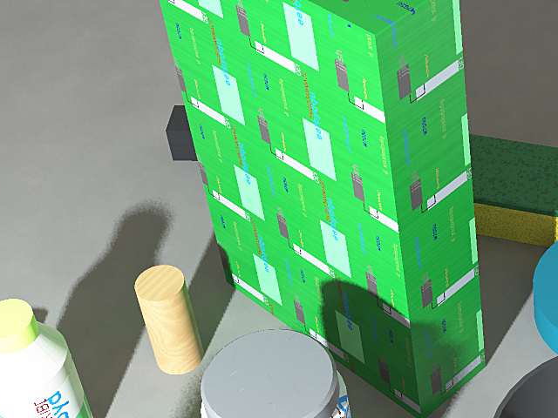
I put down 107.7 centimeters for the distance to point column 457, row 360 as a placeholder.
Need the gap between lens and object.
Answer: 87.6 centimeters
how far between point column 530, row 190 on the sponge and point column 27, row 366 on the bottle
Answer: 34.3 centimeters
